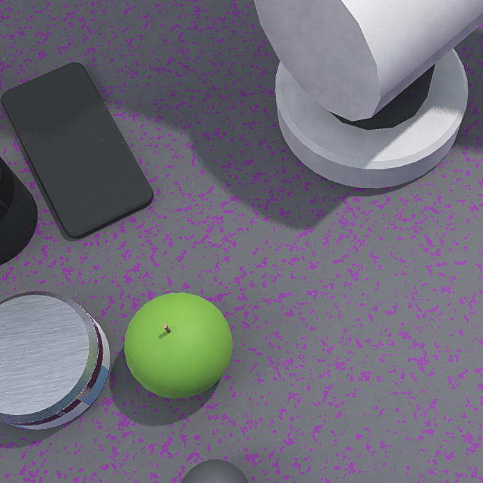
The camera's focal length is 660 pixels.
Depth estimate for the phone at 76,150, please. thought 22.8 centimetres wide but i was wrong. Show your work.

Actual span: about 6.7 cm
Endpoints: (34, 169), (117, 128)
Apparent span = sqrt((117 - 34)^2 + (169 - 128)^2) = 93 px
Depth = focal length * actual span / apparent span = 660 * 6.7 / 93 = 47.5 cm
